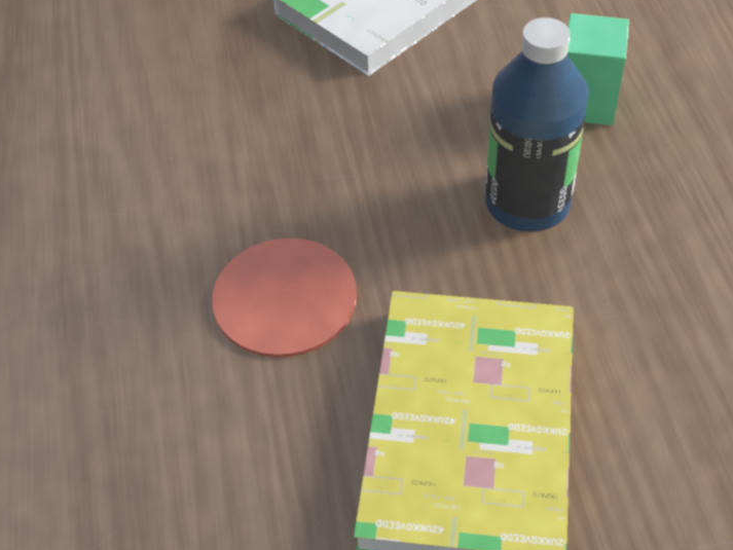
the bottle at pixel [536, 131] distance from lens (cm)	72.3
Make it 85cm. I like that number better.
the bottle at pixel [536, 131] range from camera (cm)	72.3
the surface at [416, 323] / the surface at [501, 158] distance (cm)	13.2
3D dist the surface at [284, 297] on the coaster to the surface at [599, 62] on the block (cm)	29.9
